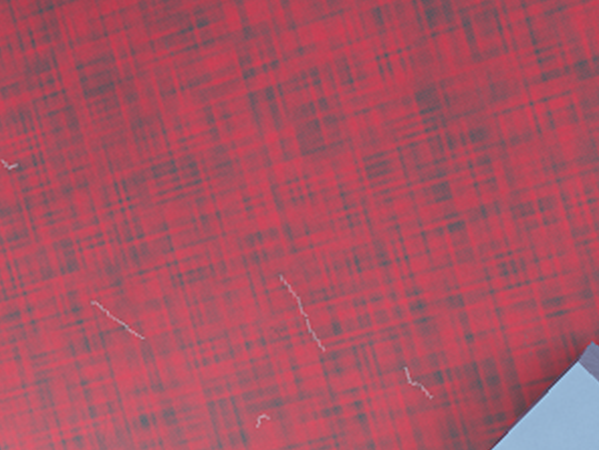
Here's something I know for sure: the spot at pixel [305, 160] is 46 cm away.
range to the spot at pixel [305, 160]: 46 cm
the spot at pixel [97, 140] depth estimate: 48 cm
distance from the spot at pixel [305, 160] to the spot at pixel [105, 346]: 9 cm
